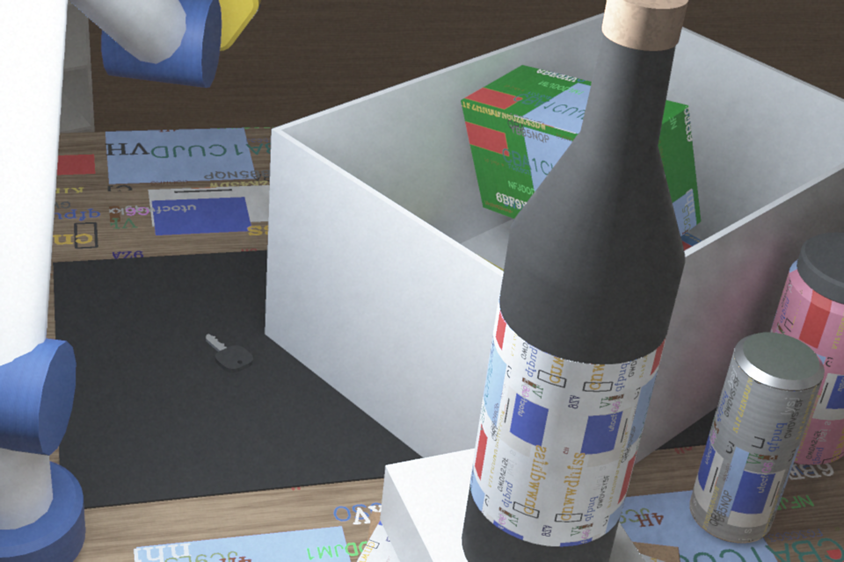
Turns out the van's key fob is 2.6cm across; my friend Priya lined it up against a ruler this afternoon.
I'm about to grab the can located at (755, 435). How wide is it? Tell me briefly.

The span of the can located at (755, 435) from edge to edge is 5cm.

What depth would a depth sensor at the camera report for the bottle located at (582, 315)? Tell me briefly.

The camera is separated from the bottle located at (582, 315) by 54cm.

